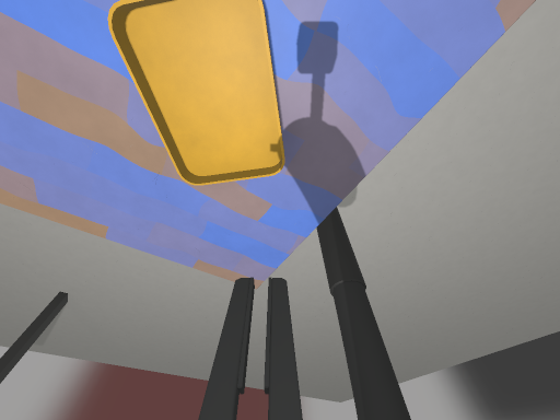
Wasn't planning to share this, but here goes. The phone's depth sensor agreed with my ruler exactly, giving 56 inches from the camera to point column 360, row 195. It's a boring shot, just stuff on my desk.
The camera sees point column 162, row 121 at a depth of 11.7 inches.
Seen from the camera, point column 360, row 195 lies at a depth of 56 inches.
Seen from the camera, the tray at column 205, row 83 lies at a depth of 10.9 inches.
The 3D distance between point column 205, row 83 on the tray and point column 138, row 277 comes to 86.1 inches.
